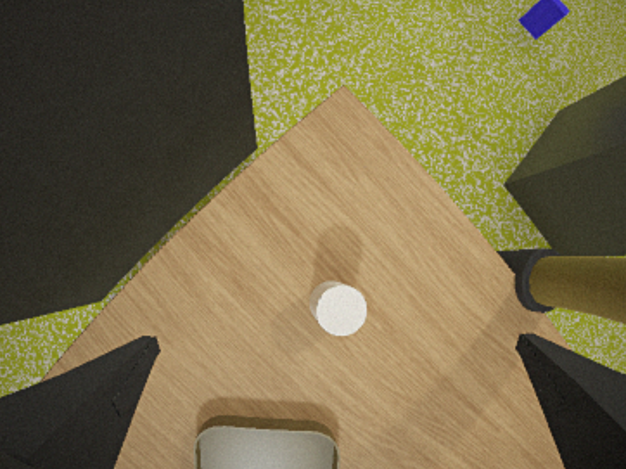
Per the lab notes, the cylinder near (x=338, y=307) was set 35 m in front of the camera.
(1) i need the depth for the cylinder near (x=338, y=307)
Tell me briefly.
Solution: I think there's been a mix-up: it looks like 34.7cm, not 35 m.
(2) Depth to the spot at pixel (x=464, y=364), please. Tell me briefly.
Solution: 42.8cm from the camera.
